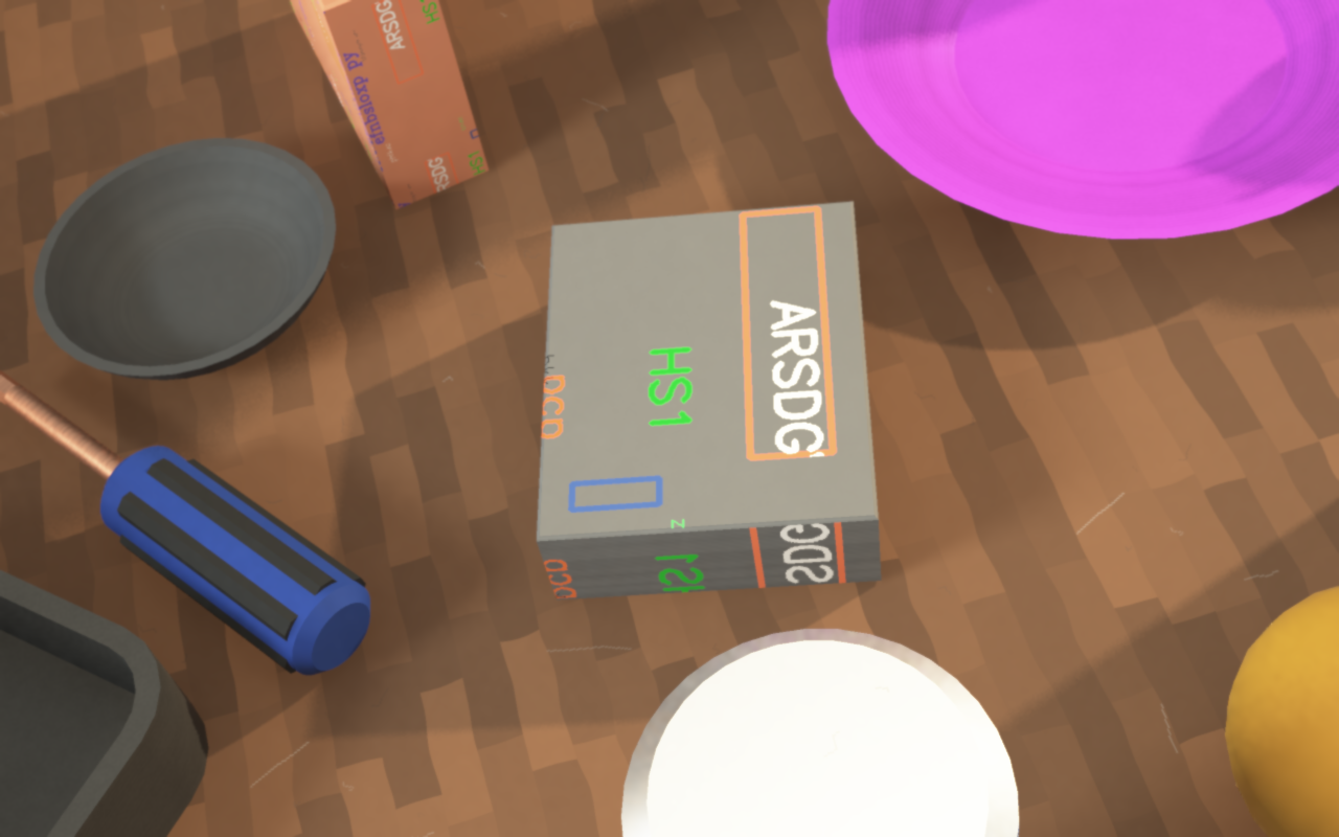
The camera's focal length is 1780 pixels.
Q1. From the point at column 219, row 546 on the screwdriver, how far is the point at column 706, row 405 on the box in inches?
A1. ~5 inches

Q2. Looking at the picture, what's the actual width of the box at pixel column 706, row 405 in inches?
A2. ~3 inches

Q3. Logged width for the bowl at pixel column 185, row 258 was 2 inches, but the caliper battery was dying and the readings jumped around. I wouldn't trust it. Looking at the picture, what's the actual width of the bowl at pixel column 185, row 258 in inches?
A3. ~3 inches

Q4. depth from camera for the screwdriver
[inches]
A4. ~16 inches

